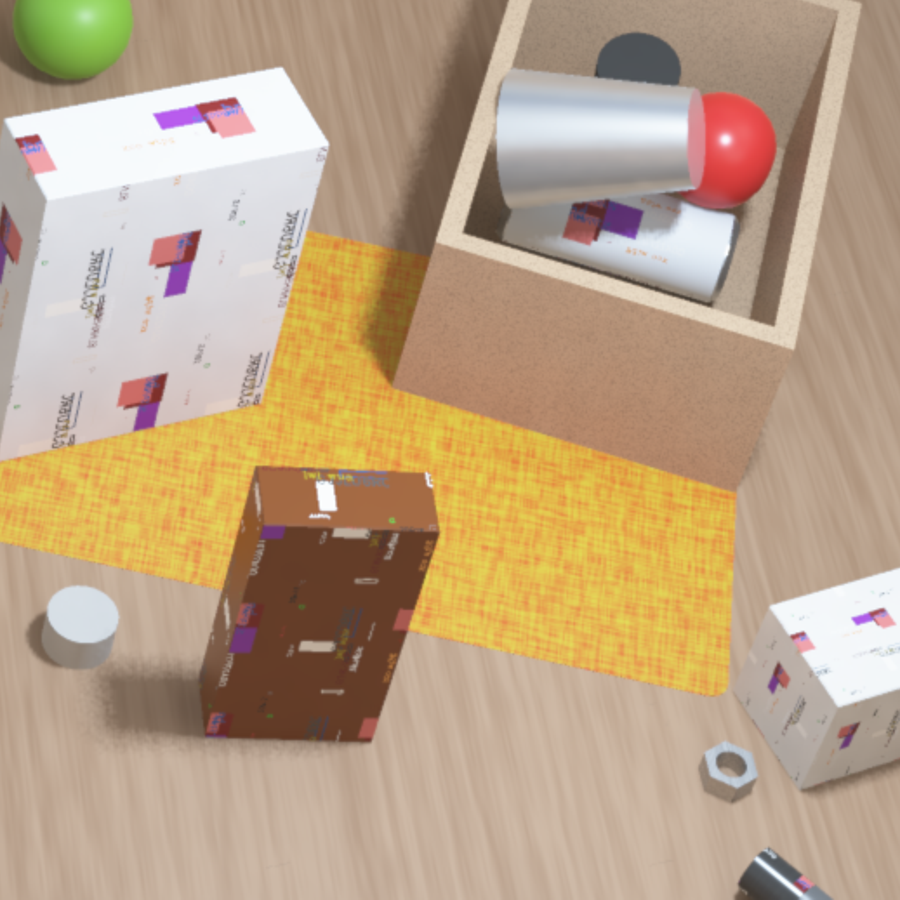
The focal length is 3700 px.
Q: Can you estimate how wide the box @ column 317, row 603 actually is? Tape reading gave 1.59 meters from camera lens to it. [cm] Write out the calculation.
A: Distance ≈ 159.0 cm, as given
Edges: (224, 579), (407, 628)
Apparent span = √((407 - 224)² + (628 - 579)²) = 189 px
Actual span = distance × apparent span / focal length = 159.0 × 189 / 3700 = 8.1 cm
